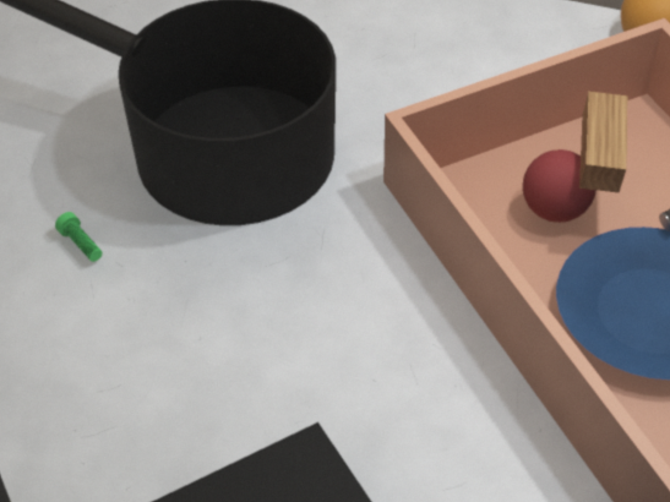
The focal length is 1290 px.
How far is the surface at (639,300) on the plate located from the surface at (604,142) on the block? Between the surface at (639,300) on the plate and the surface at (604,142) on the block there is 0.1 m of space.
0.1 m
